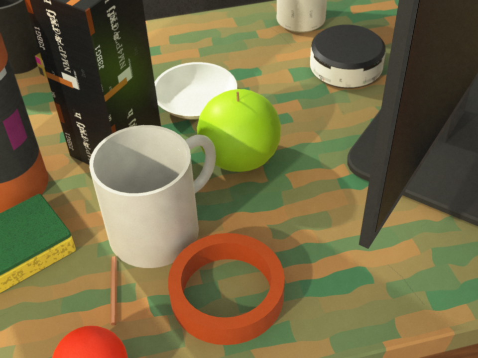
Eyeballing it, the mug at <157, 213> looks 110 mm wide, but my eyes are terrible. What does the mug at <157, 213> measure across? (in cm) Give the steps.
Depth ≈ 57.1 cm
Opposite edges: (94, 185), (195, 206)
Span in the image = sqrt((195 - 94)^2 + (206 - 185)^2) = 103 px
Focal length ≈ 670 px
True span = depth * span in the image / focal length = 57.1 * 103 / 670 = 8.8 cm
